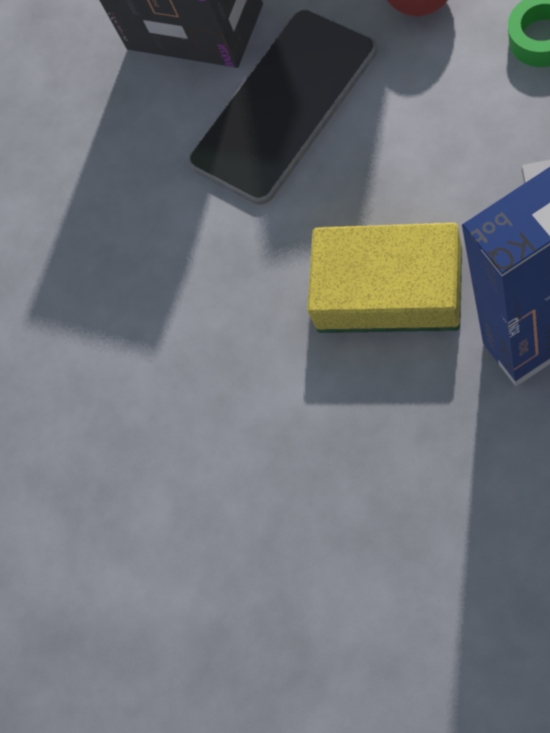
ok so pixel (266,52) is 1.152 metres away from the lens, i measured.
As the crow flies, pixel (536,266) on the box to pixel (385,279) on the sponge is 0.203 metres.
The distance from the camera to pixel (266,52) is 1.152 metres.
